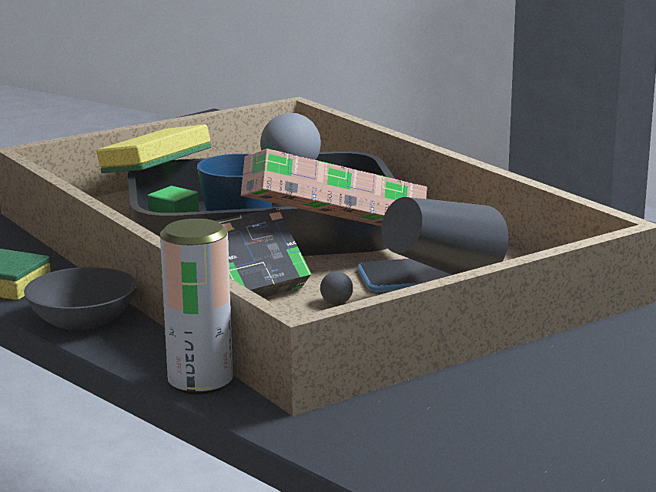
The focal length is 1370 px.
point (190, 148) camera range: 1509 millimetres
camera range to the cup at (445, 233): 1219 millimetres
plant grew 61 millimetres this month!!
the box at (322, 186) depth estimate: 1291 millimetres
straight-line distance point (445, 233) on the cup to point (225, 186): 264 millimetres
